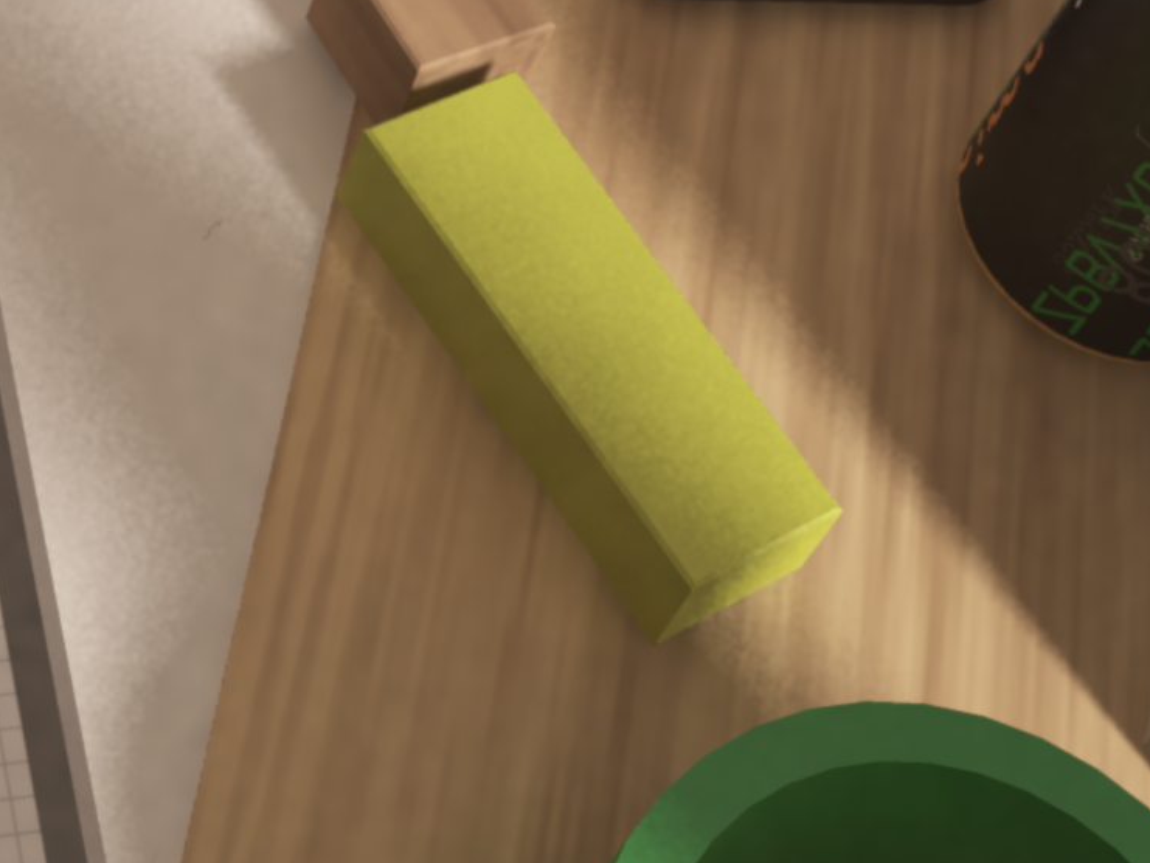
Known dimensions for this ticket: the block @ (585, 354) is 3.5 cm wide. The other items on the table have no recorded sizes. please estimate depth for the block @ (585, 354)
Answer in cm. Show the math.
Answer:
Real size ≈ 3.5 cm (given)
Edges: (491, 412), (674, 284)
Size in pixels = √((674 - 491)² + (412 - 284)²) = 223 px
Focal length ≈ 3010 px
Distance = focal length × real size / size in pixels = 3010 × 3.5 / 223 = 47.2 cm
